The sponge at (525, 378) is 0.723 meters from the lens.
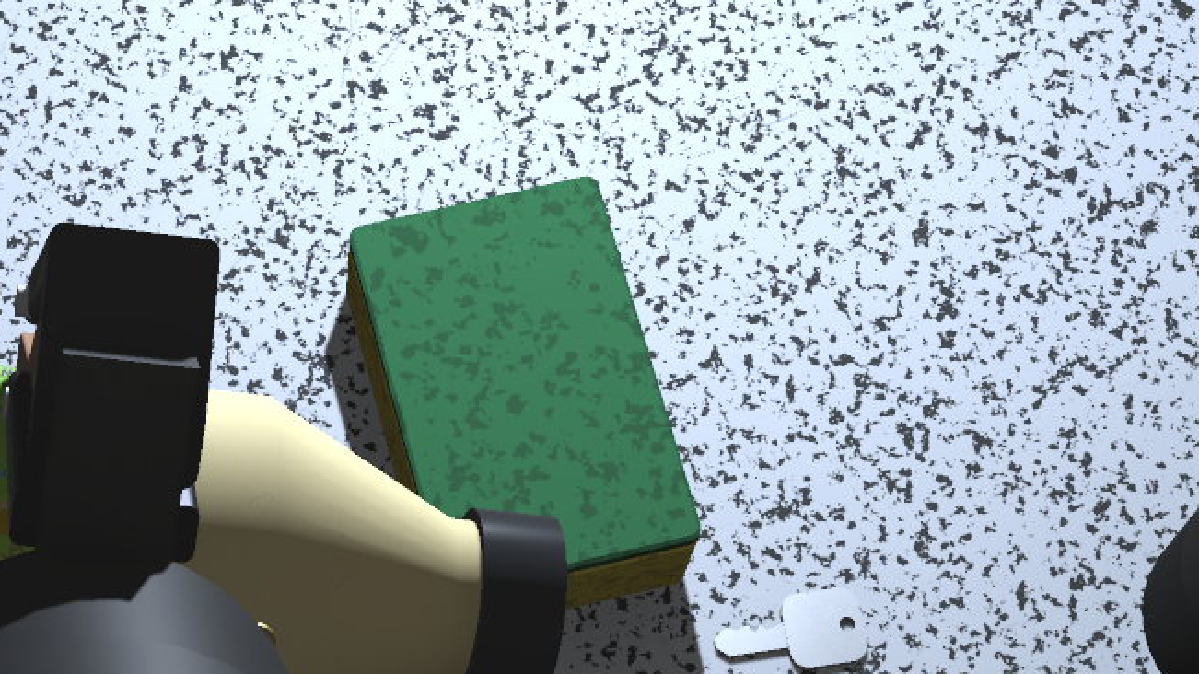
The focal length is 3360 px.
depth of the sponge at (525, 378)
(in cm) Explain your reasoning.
Depth ≈ 72.3 cm (your figure)
No estimate is needed, so the answer is 72.3 cm.
